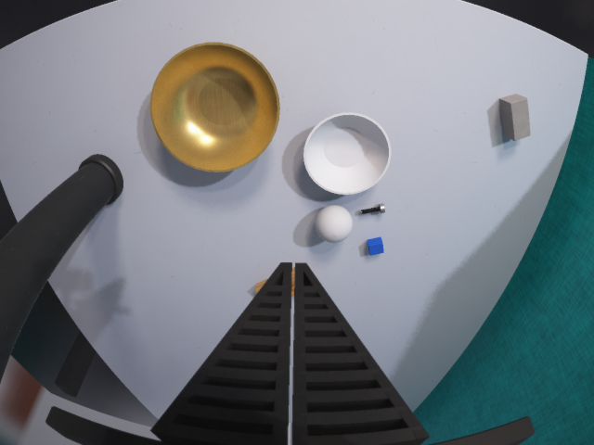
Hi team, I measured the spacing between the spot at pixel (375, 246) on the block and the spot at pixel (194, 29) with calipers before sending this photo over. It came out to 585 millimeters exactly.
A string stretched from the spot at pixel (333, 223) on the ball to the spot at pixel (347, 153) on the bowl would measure 139 millimeters.
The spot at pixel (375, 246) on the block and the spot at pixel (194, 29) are 585 millimeters apart.
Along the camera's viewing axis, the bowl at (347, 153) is 562 millimeters out.
